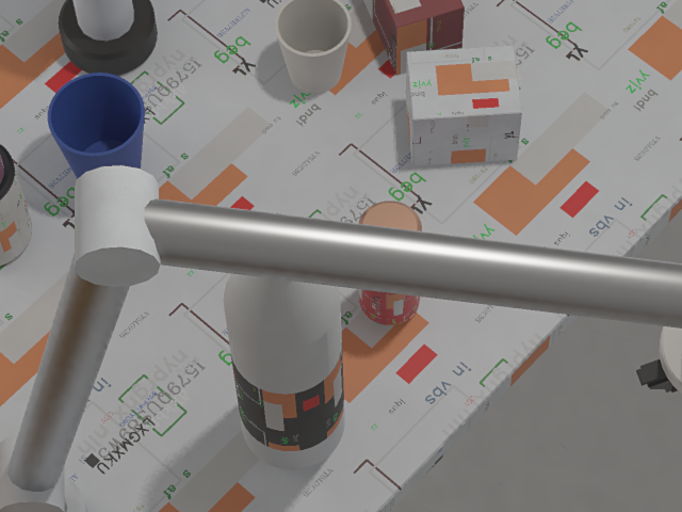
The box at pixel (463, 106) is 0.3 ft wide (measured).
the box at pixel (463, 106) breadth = 0.3 ft.
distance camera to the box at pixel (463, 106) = 5.7 ft.
